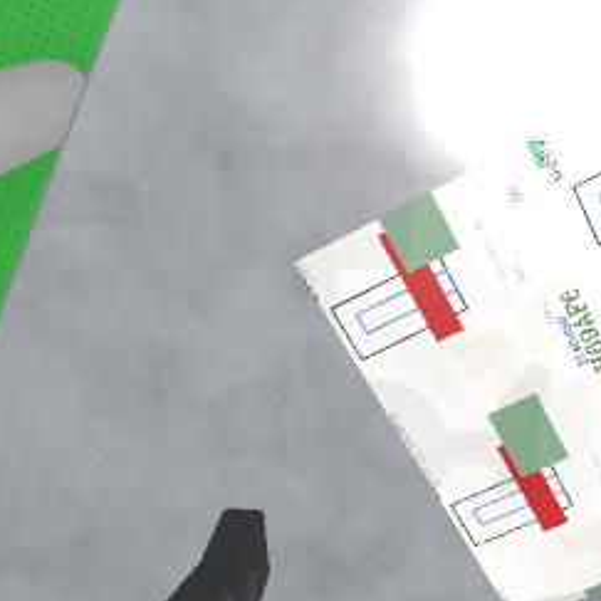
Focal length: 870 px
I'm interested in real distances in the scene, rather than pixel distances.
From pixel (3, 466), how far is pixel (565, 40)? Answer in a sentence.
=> The straight-line distance between pixel (3, 466) and pixel (565, 40) is 11.8 inches.
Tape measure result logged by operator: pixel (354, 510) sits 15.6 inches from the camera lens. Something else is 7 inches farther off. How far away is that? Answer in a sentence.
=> Going by the figure you gave, it's 22.6 inches.
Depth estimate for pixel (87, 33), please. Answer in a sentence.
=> Pixel (87, 33) has a depth from the camera of 42.5 inches.
